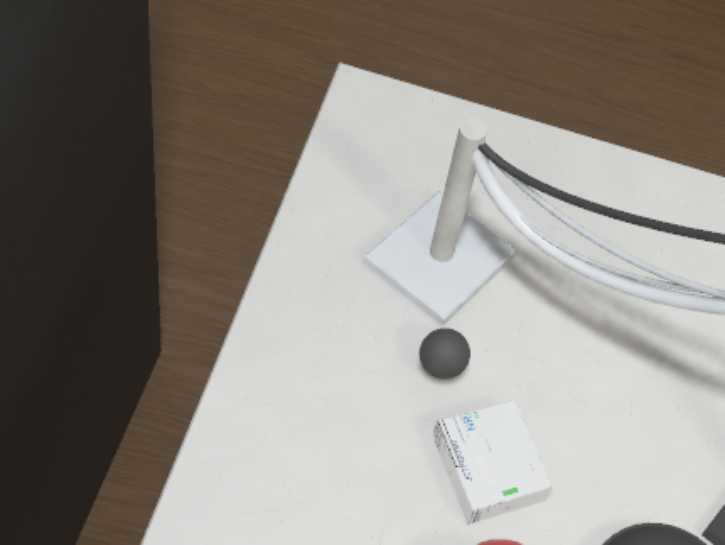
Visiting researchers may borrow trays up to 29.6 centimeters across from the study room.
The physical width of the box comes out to 7.4 centimeters.
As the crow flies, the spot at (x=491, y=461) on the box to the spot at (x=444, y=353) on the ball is 9.8 centimeters.
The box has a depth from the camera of 109.3 centimeters.
